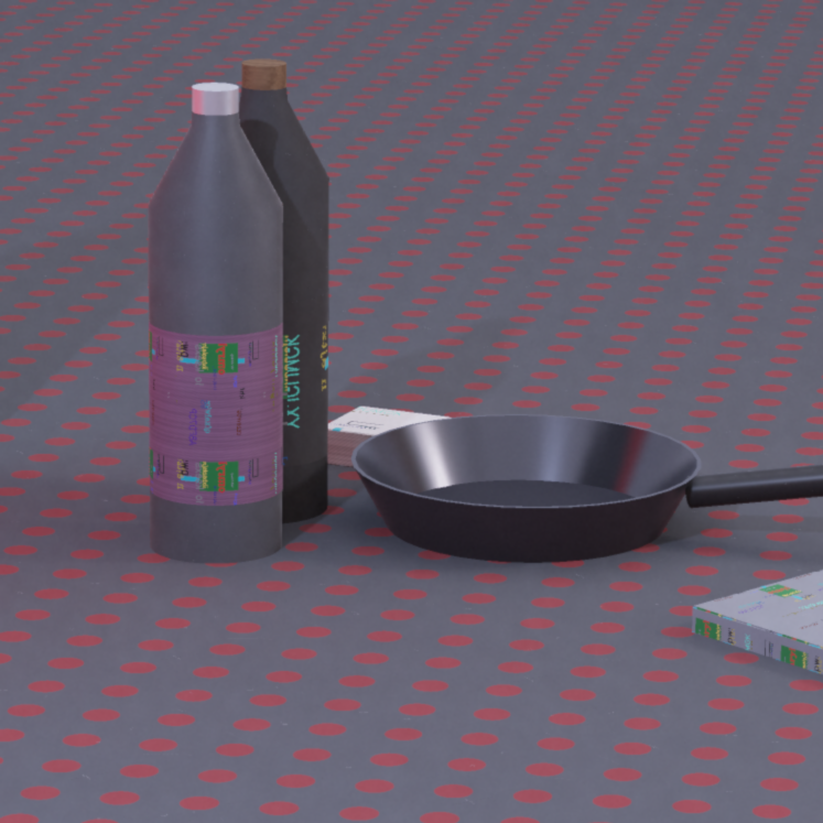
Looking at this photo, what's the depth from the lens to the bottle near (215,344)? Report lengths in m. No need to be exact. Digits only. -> 2.7
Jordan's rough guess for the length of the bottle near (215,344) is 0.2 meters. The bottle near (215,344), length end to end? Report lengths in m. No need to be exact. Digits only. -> 0.3
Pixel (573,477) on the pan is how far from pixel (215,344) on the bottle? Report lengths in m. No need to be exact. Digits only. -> 0.3
